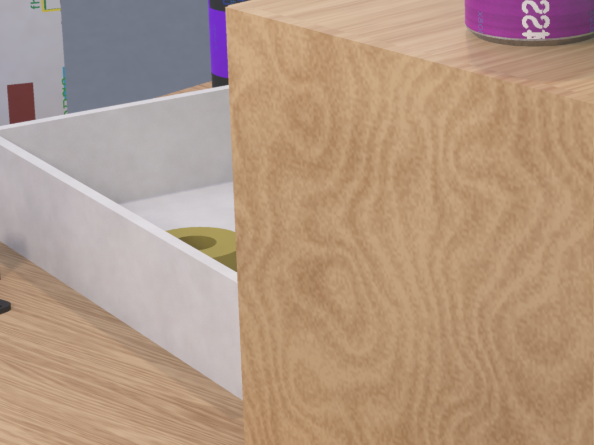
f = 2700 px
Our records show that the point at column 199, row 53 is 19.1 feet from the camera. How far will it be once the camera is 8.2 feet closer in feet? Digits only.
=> 10.9
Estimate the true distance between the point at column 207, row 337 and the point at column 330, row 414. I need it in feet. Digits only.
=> 0.7
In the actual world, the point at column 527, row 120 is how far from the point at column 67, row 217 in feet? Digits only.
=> 2.2
